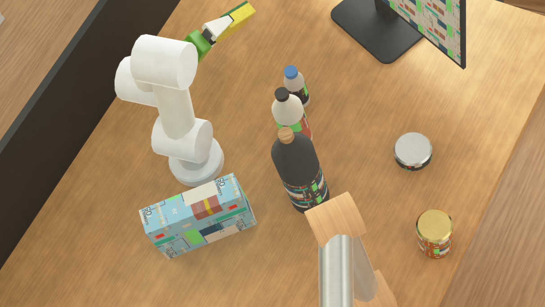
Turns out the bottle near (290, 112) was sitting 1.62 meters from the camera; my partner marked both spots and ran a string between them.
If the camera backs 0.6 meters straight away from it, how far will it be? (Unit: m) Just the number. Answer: 2.22
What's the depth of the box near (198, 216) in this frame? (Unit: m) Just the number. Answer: 1.58
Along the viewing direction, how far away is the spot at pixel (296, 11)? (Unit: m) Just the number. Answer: 1.89
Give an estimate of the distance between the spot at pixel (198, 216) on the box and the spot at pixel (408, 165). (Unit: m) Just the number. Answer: 0.4
